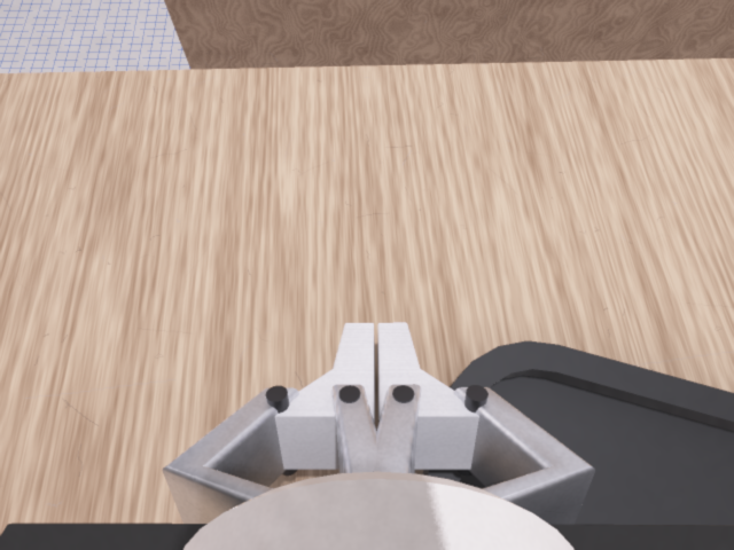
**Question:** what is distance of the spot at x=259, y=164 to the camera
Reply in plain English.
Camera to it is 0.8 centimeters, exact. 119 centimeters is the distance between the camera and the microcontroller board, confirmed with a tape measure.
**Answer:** Roughly 16 centimeters. The 0.8 centimeters figure must have the wrong number or unit.

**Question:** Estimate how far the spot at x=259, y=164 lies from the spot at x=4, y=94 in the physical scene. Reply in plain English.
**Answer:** Roughly 10 centimeters in a straight line.

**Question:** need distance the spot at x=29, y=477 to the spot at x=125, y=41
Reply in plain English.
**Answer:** approx 113 centimeters

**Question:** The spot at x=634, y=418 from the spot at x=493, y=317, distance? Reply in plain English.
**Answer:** I get 4 centimeters.

